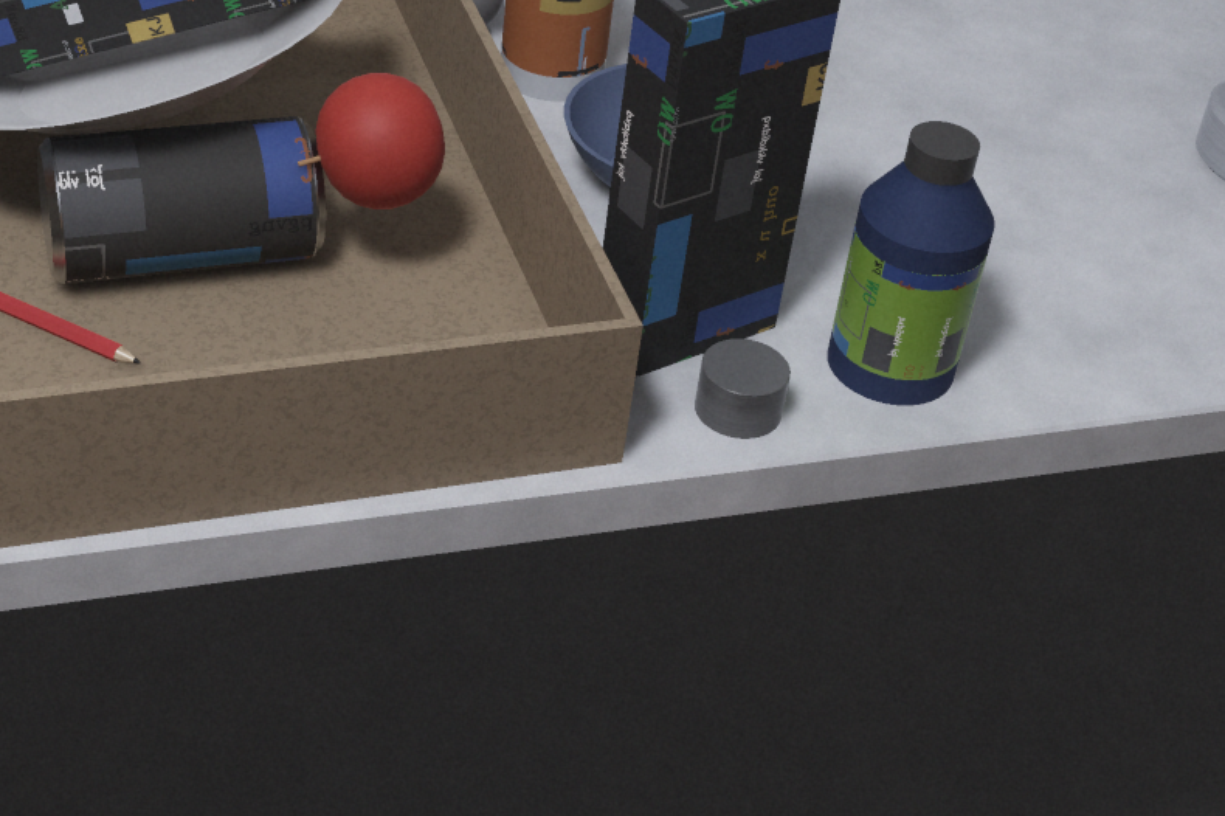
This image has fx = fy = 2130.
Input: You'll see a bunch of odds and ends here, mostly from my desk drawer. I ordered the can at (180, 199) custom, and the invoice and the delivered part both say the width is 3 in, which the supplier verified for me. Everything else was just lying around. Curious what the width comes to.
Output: 3 in wide.
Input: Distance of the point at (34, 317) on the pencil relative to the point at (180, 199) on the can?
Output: 3.8 in
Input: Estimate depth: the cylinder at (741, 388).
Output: 42.6 in from the camera.
